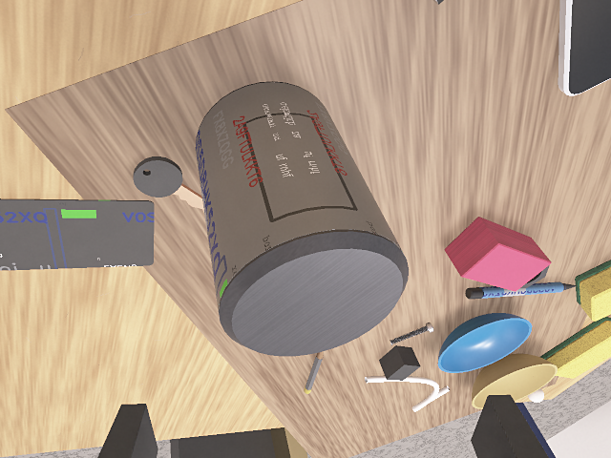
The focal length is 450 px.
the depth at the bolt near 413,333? 434 mm
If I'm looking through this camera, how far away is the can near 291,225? 149 mm
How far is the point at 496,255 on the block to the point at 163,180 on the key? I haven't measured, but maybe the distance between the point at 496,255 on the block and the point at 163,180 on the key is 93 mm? 235 mm
